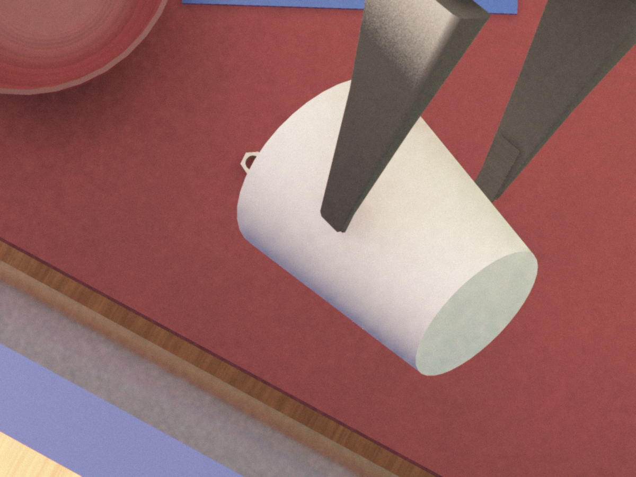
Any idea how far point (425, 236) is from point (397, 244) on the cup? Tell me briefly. It's about 11 millimetres.
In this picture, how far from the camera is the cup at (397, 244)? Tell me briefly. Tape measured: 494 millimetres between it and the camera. It's 494 millimetres, as stated.
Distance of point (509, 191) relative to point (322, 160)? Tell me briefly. 296 millimetres
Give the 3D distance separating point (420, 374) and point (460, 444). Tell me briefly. I get 47 millimetres.
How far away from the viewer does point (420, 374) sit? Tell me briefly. It's 771 millimetres away.
